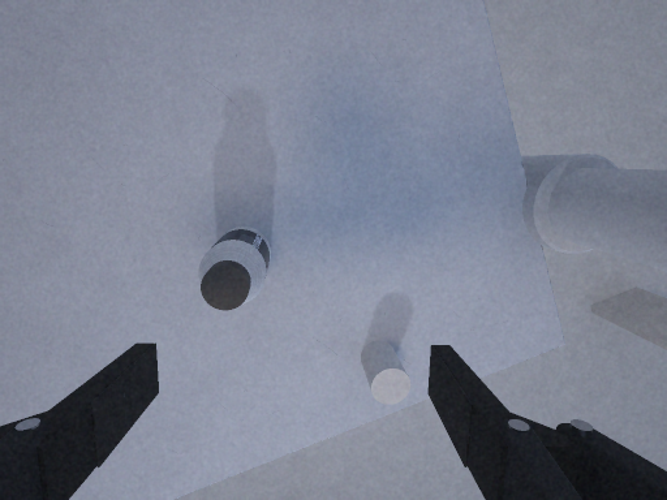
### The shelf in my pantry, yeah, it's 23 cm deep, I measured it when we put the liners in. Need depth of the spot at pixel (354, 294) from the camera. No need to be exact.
Approximately 36 cm

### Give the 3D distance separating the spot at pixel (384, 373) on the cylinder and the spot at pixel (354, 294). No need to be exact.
Approximately 8 cm

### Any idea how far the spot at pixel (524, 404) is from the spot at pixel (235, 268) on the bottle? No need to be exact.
Approximately 163 cm

